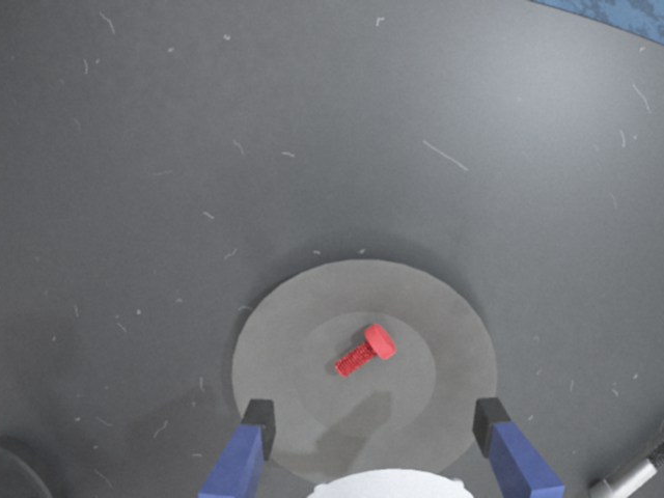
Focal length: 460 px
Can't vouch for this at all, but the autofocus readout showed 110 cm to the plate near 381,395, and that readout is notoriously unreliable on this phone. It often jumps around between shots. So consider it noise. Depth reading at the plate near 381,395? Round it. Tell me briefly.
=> Its depth is about 25 cm.
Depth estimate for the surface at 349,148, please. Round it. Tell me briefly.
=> 23 cm.
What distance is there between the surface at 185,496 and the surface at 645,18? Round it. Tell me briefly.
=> ~117 cm
